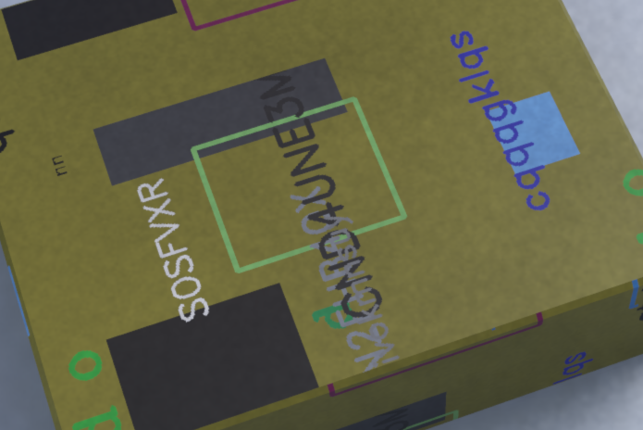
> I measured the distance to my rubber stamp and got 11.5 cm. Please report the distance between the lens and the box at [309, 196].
approximately 24.2 cm
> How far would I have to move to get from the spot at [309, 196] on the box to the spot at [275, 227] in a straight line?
approximately 0.7 cm
